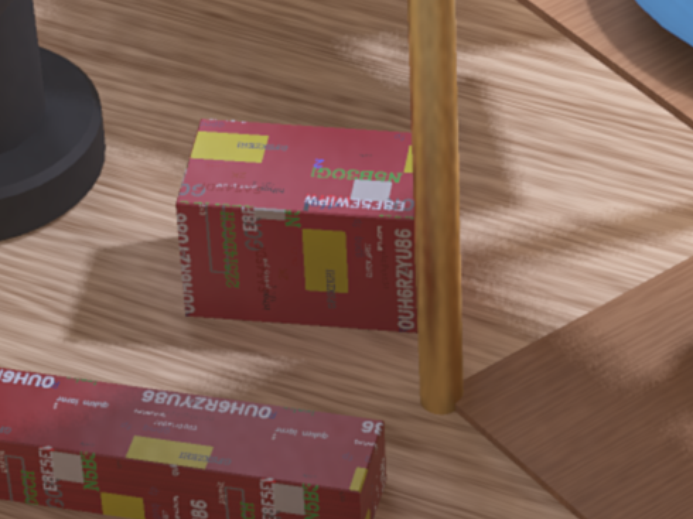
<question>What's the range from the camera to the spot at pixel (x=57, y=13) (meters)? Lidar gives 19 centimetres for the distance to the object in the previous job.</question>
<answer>1.9 m</answer>
